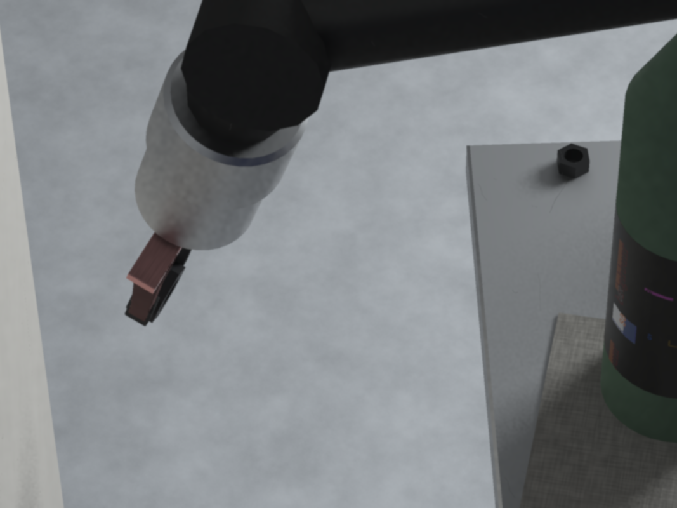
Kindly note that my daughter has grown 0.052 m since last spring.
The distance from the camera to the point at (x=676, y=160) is 1.5 m.
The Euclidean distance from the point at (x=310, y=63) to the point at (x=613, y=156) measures 0.6 m.
